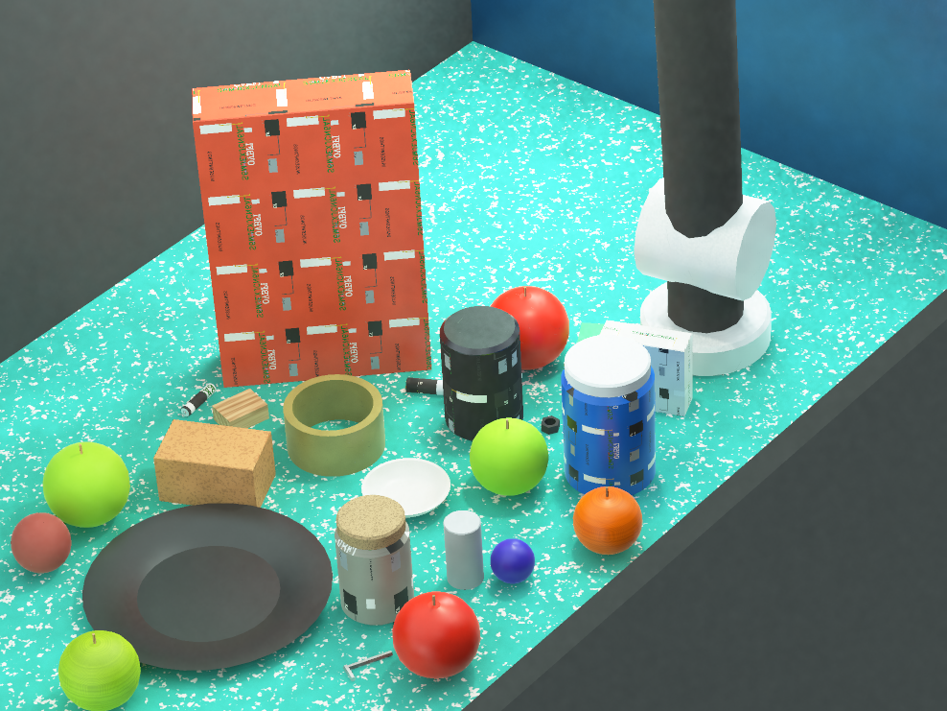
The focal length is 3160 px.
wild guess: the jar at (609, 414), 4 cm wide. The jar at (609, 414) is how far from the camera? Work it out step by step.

Real size ≈ 8.2 cm
Edges: (562, 416), (654, 414)
Size in the image = √((654 − 562)² + (416 − 414)²) = 92 px
Depth = focal length × real size ÷ size in the image = 3160 × 8.2 ÷ 92 = 281.7 cm
